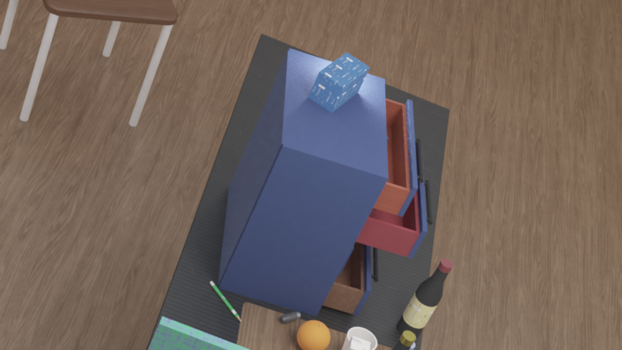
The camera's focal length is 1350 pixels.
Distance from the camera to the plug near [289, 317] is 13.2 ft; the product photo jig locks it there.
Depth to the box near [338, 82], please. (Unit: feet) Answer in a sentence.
The range from the camera to the box near [338, 82] is 12.7 ft.
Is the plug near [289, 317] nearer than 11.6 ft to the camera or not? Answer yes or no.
no
